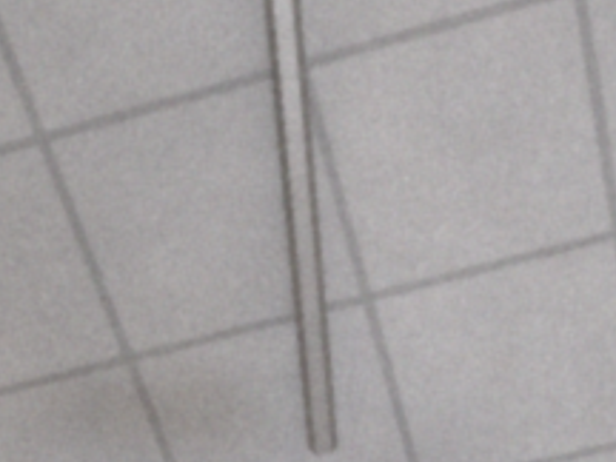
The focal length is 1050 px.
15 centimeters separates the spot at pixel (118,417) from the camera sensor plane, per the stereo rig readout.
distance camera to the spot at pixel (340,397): 15 centimeters
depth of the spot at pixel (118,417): 15 centimeters
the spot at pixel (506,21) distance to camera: 13 centimeters
